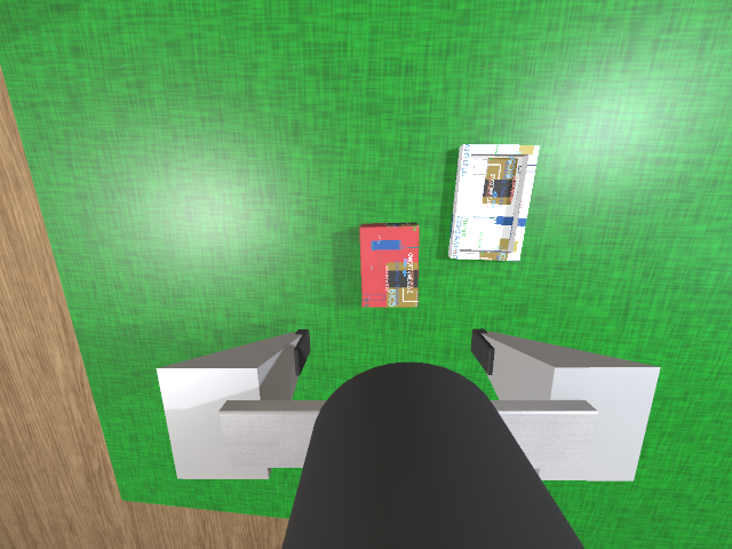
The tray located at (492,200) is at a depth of 11.2 inches.
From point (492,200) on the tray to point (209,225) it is 12 inches.
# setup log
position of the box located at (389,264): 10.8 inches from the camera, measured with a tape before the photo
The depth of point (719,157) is 10.2 inches.
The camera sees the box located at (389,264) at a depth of 10.8 inches.
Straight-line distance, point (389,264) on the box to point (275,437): 8.1 inches.
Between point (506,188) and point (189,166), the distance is 13 inches.
